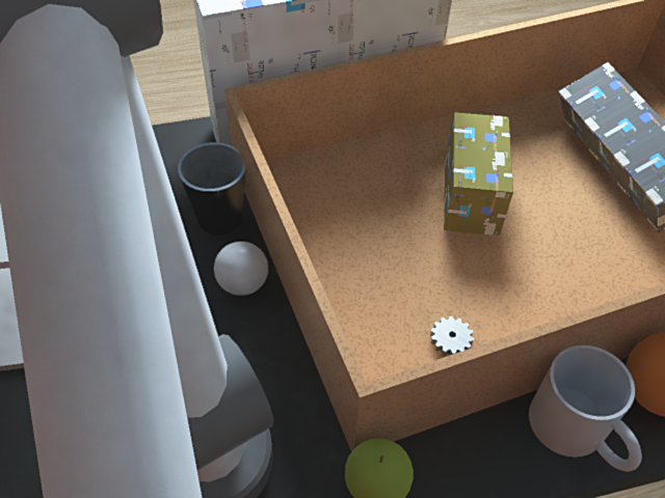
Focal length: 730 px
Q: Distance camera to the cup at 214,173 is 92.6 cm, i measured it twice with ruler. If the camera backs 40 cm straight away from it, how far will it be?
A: 132.6 cm
